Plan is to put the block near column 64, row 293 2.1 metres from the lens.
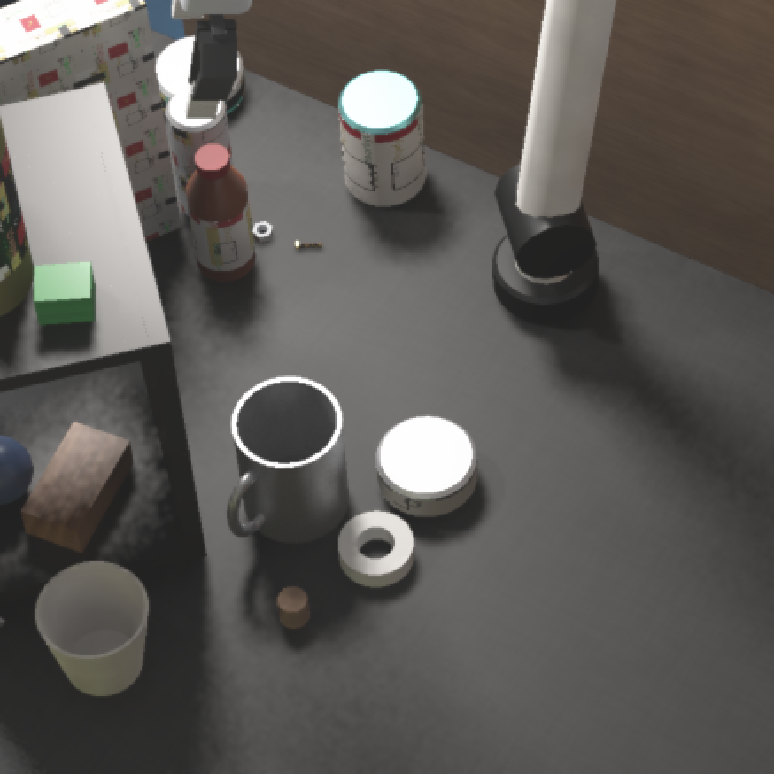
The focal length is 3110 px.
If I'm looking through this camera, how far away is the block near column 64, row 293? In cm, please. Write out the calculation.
True size ≈ 4.6 cm
Opposite edges: (33, 295), (93, 291)
Size in the image = √((93 - 33)² + (295 - 291)²) = 60 px
Depth = focal length × true size / size in the image = 3110 × 4.6 / 60 = 238.4 cm
